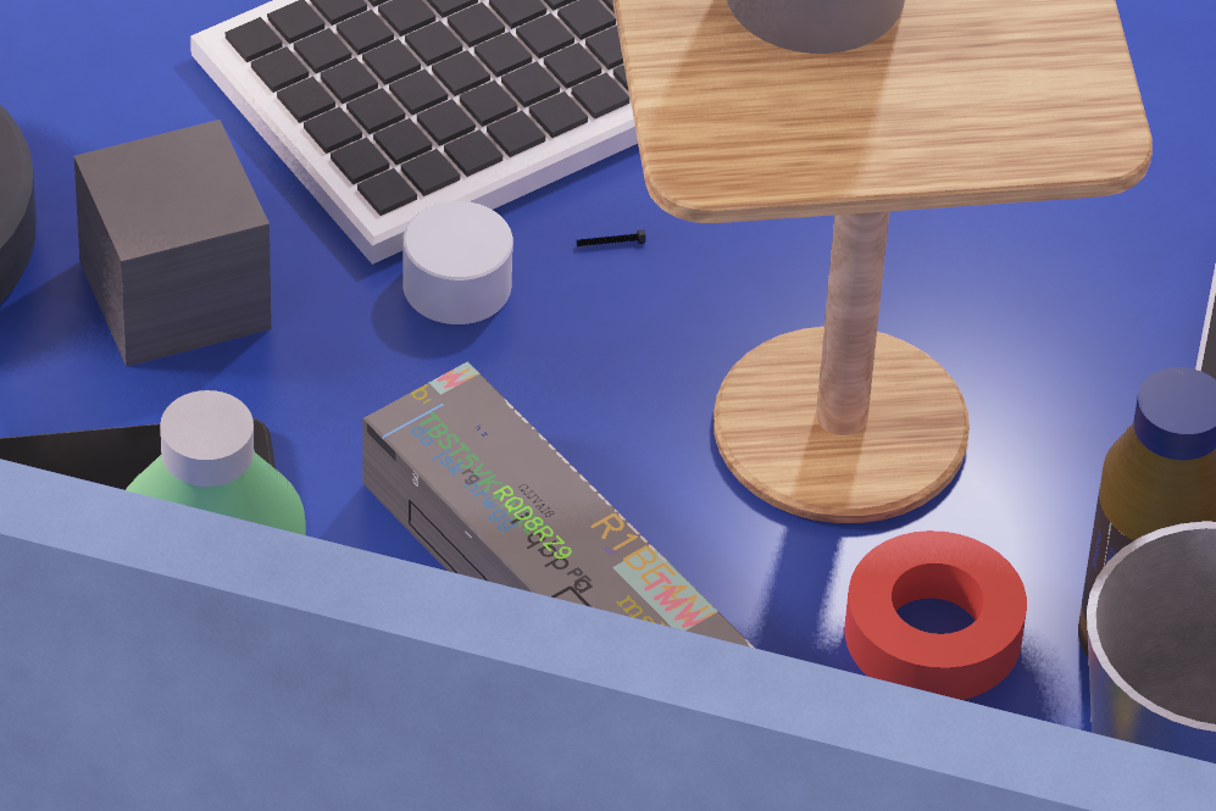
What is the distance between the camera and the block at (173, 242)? ~1.96 metres
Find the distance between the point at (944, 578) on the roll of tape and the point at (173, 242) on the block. ~0.3 metres
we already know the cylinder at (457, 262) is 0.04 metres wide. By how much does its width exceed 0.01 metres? 0.03 metres
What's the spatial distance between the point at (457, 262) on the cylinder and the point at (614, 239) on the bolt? ~0.07 metres
